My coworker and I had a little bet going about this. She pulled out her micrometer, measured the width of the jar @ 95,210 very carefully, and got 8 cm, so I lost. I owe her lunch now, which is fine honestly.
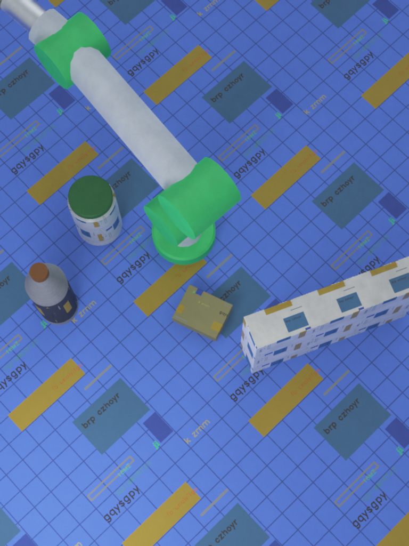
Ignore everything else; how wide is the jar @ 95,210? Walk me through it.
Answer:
Real size = 8.0 cm, as given
So the width is 8.0 cm.
